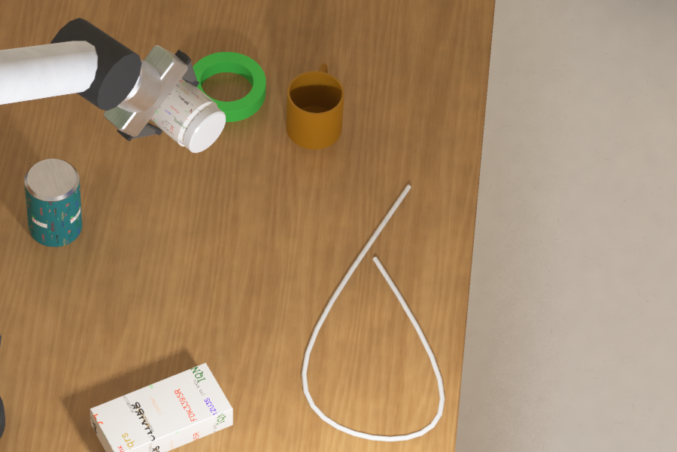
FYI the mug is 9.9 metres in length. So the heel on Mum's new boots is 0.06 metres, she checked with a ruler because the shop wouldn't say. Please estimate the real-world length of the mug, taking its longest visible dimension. Roughly 0.11 metres. The 9.9 metres figure must have the wrong number or unit.
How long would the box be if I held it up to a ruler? 0.17 metres
